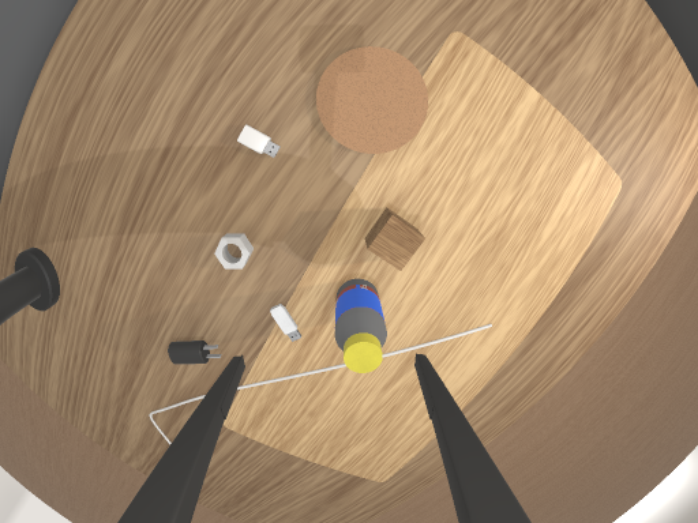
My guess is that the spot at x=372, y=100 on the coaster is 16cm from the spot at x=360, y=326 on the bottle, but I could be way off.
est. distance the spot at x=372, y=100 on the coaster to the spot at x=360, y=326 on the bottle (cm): 20
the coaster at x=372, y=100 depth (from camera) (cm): 28.2
